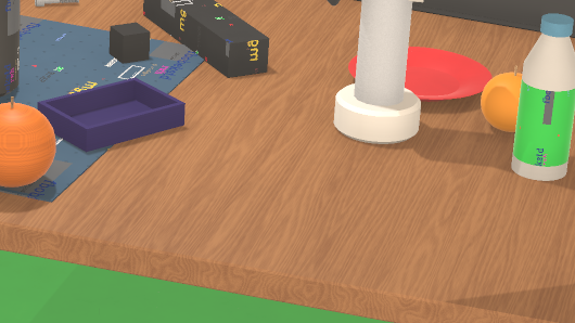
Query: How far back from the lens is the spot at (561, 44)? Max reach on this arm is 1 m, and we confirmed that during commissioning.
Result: ~1.92 m.
